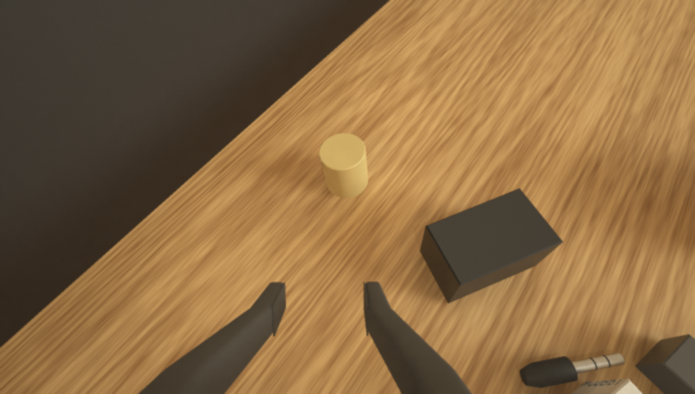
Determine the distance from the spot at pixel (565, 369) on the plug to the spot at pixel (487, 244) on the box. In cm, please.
7.8 cm
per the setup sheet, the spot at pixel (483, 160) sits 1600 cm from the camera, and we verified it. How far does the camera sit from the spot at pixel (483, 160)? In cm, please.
It looks closer to 27.1 cm, so I'd double-check that 1600 cm.
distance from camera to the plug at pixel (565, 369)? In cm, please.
18 cm
